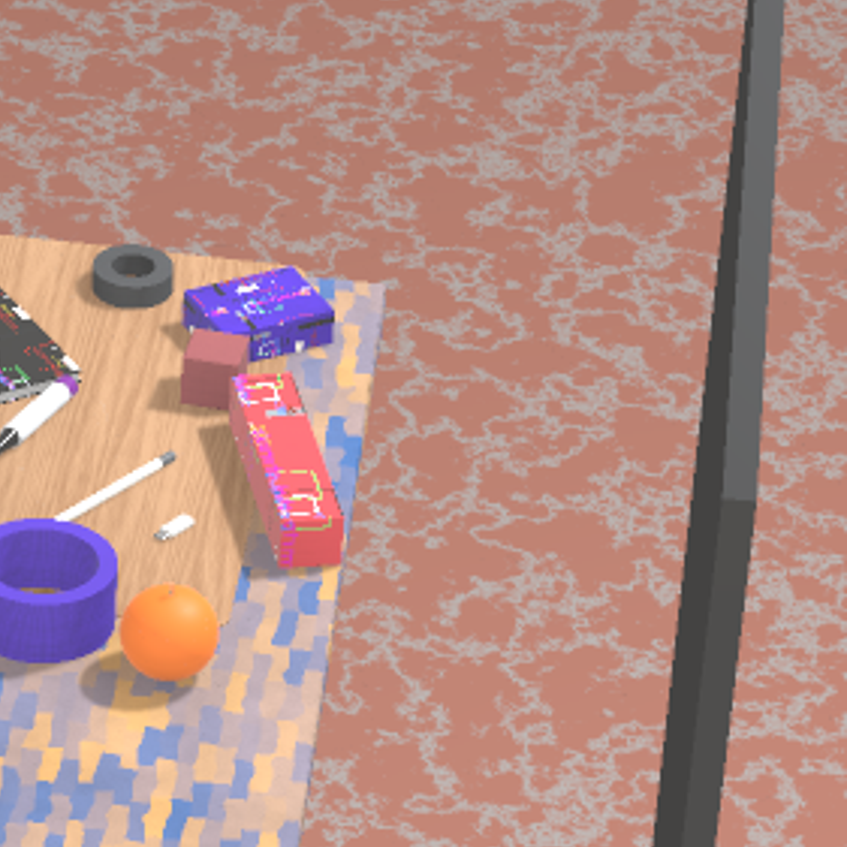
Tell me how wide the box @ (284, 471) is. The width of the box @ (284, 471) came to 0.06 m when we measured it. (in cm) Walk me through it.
True size = 6.0 cm (from the question)
Answer: 6.0 cm
